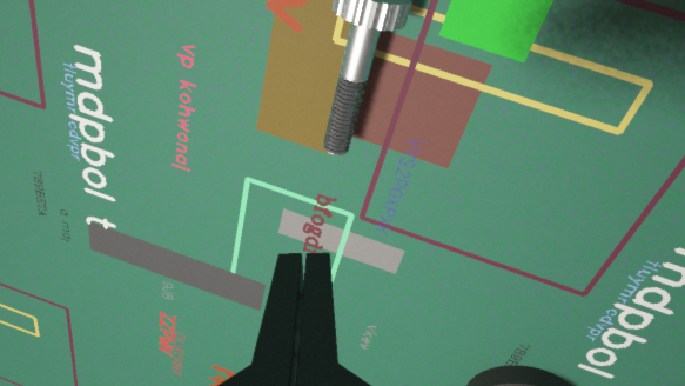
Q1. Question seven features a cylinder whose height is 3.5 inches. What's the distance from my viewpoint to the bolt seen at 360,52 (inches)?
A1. around 10.7 inches

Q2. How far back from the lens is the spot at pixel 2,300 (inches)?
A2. around 20.6 inches

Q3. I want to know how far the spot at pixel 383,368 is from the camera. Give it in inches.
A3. around 17.3 inches

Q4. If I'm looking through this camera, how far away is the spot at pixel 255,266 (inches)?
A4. around 16.2 inches

